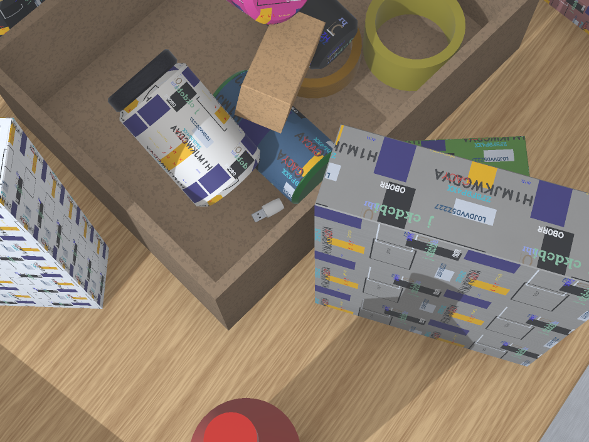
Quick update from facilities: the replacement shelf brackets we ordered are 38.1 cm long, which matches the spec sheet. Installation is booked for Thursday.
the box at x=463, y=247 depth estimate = 58.7 cm
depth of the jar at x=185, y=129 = 78 cm
